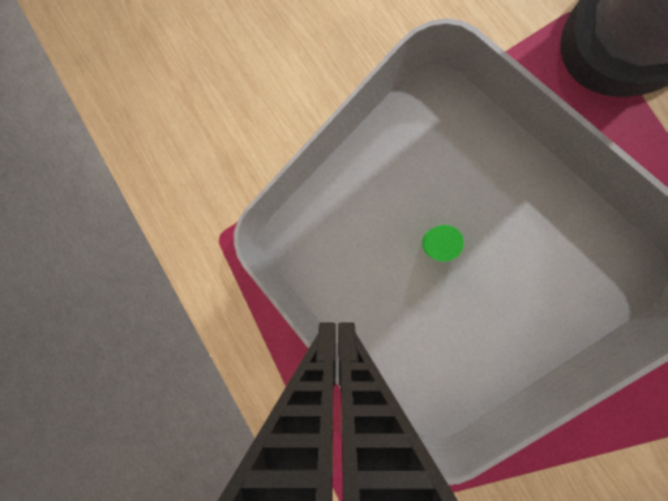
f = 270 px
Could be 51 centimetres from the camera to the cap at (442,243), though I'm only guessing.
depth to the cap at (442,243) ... 19 centimetres
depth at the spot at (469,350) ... 22 centimetres
